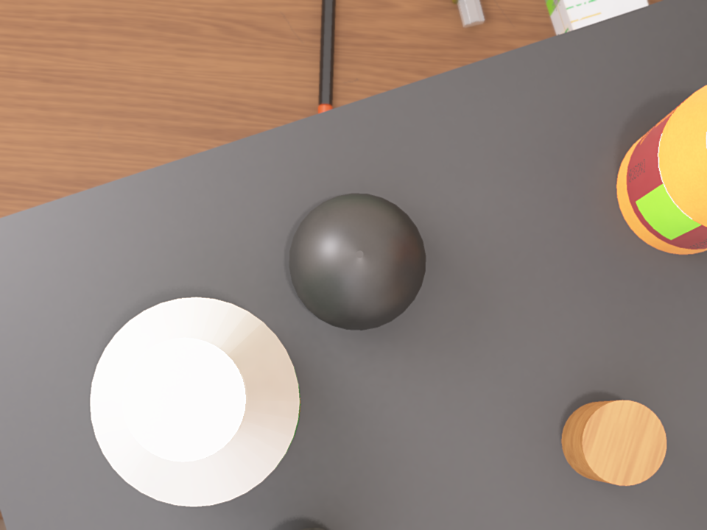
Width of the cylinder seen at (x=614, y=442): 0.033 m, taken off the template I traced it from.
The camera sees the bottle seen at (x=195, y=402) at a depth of 0.482 m.
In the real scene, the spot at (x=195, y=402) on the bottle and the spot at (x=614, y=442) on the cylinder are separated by 0.195 m, point to point.
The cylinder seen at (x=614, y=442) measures 0.033 m across.
